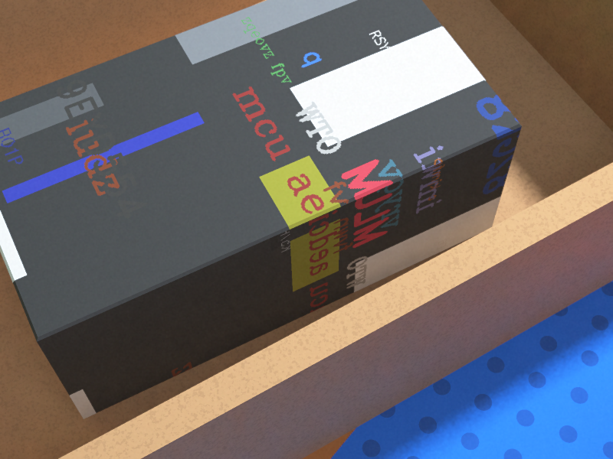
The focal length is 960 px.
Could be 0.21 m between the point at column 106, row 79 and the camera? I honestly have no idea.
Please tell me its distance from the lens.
approximately 0.324 m
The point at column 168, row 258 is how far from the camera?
approximately 0.288 m
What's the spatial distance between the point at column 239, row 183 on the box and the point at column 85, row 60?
approximately 0.135 m
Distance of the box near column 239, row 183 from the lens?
approximately 0.302 m
